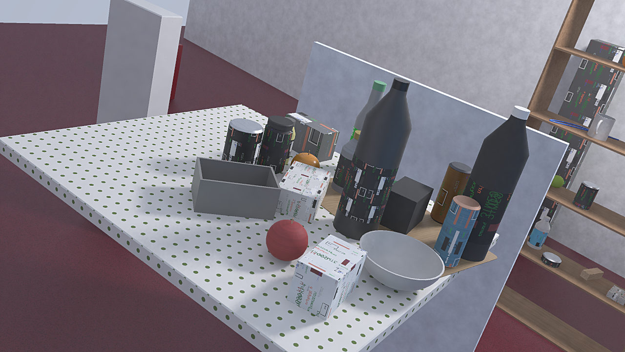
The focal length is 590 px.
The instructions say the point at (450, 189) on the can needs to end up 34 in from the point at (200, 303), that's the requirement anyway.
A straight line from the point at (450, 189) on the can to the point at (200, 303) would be 24 in long.
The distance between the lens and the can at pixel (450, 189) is 50 in.
